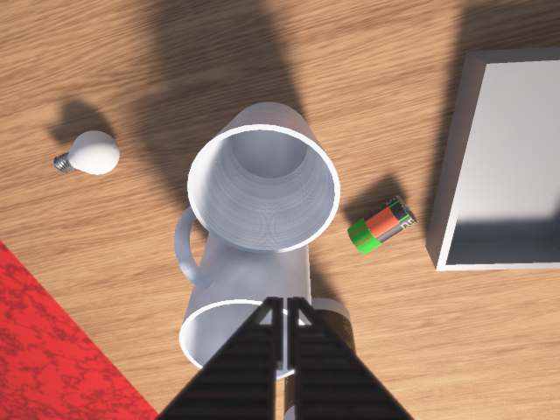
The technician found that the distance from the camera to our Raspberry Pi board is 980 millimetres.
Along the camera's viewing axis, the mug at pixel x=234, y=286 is 236 millimetres out.
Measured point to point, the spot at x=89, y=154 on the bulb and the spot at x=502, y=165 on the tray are 304 millimetres apart.
